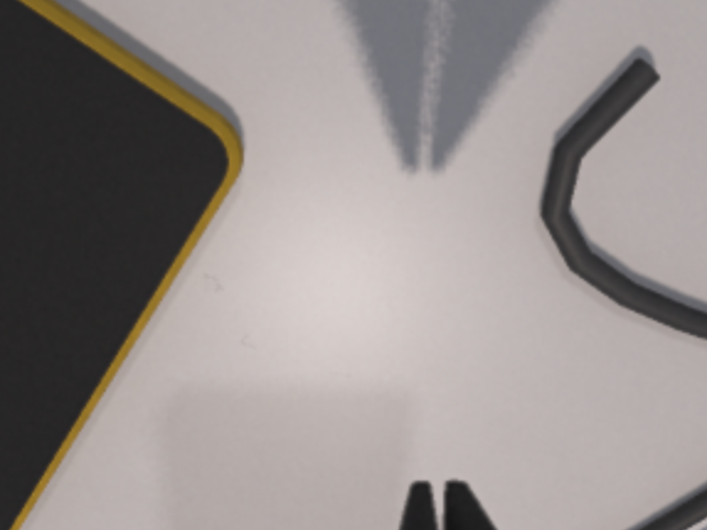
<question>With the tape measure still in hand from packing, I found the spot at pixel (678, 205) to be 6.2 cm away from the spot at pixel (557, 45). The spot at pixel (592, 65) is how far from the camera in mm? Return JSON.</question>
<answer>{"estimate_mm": 180}</answer>
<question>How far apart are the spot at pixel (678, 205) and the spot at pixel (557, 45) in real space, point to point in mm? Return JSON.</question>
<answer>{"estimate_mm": 62}</answer>
